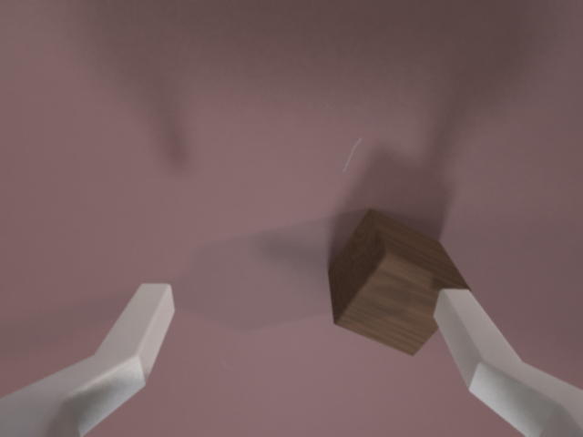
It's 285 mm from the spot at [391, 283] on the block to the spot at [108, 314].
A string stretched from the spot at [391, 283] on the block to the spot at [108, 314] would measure 285 mm.
